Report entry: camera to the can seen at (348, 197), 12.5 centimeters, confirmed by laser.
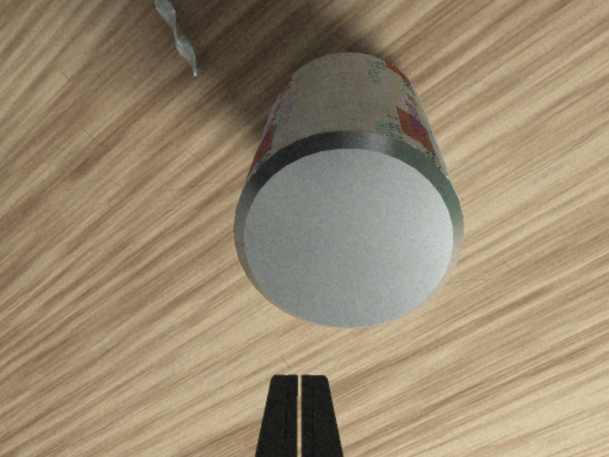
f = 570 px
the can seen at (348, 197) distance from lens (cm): 12.5
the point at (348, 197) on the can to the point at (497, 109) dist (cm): 9.4
